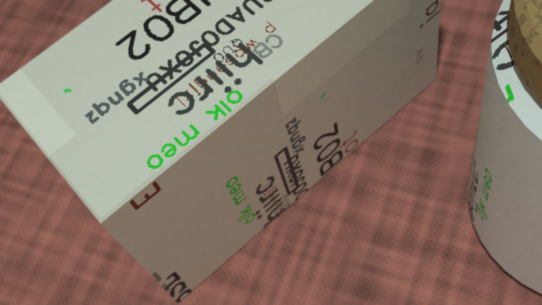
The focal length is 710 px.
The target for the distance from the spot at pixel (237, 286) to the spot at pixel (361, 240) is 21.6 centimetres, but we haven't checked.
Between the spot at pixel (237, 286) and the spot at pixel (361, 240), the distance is 4.5 centimetres.
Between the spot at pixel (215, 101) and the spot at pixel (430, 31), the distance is 8.6 centimetres.
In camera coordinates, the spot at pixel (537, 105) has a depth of 15.4 centimetres.
